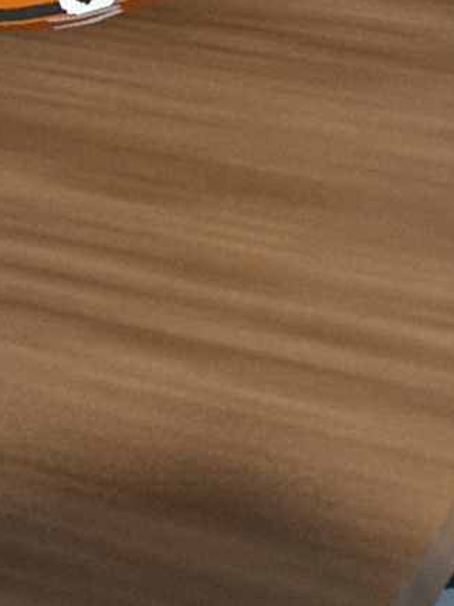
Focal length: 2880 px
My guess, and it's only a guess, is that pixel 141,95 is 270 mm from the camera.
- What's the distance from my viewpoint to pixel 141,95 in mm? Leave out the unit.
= 298
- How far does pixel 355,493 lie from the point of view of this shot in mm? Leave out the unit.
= 251
